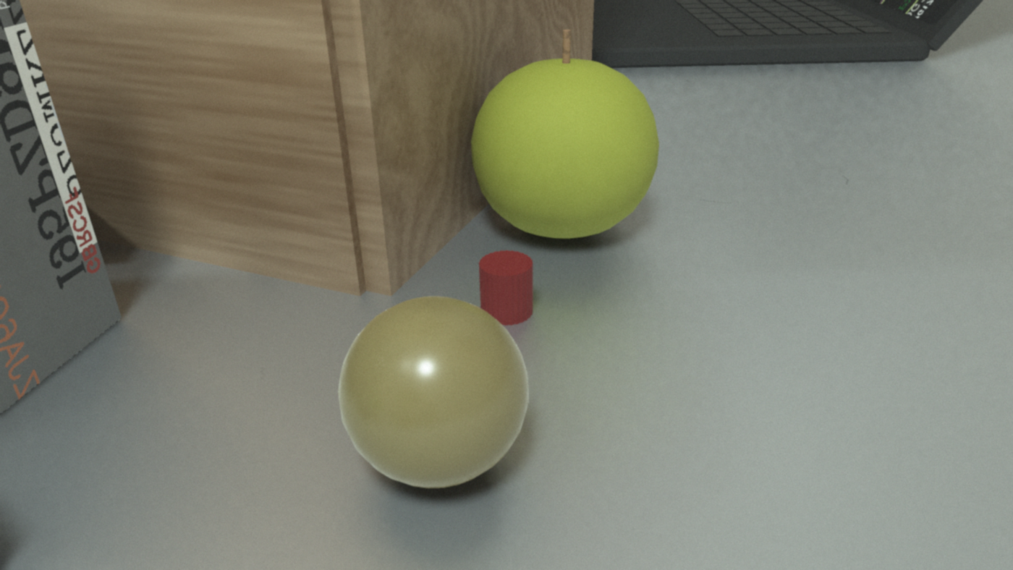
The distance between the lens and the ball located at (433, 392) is 14.1 cm.
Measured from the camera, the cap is 21.2 cm away.
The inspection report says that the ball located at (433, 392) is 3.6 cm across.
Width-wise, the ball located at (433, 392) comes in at 3.6 cm.
